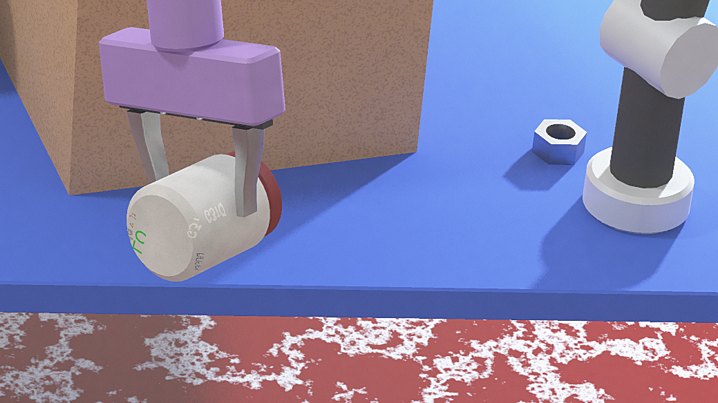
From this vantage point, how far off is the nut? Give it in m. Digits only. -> 2.72
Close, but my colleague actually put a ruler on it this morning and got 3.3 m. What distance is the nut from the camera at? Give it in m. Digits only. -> 3.3
